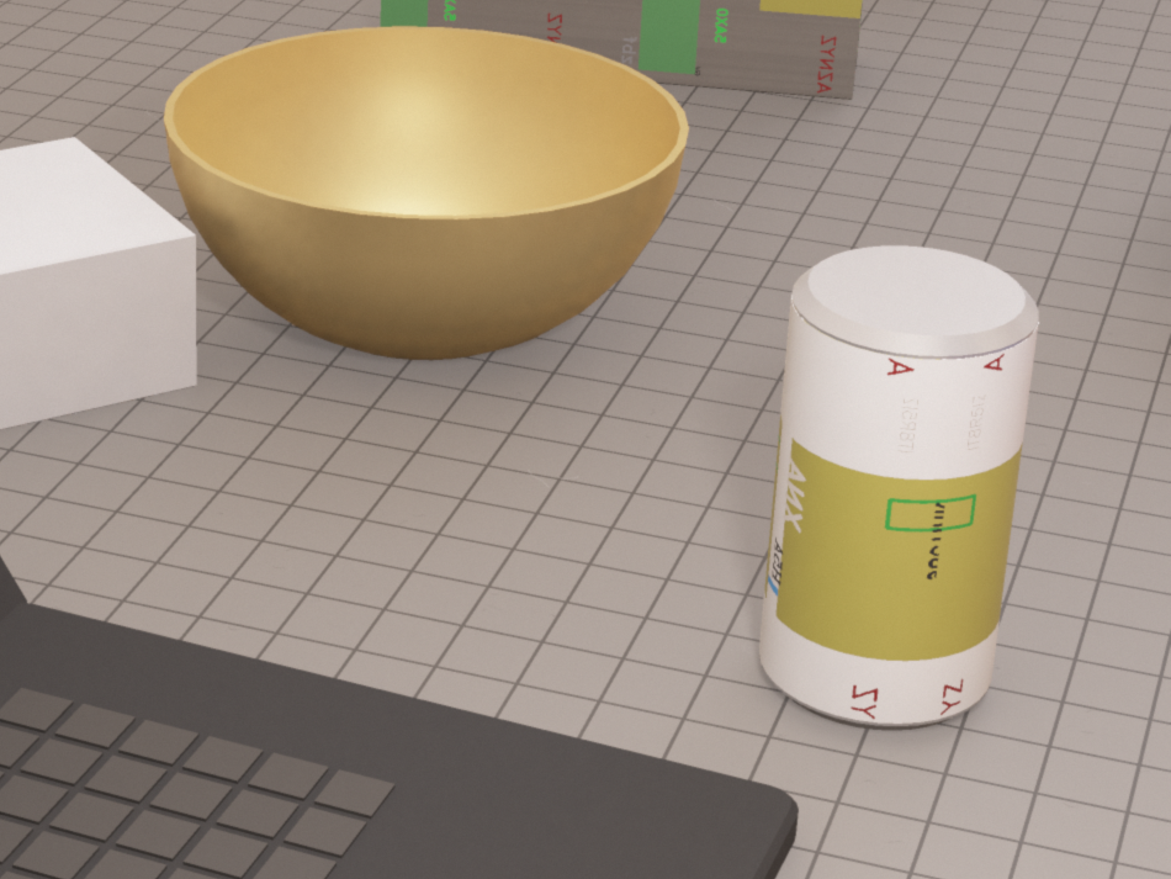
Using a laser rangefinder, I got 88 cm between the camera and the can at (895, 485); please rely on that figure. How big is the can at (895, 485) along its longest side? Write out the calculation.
Depth ≈ 88.0 cm (given)
Opposite edges: (872, 729), (920, 248)
Apparent size = √((920 - 872)² + (729 - 248)²) = 483 px
Focal length ≈ 3000 px
Physical size = depth · apparent size / focal length = 88.0 · 483 / 3000 = 14.2 cm
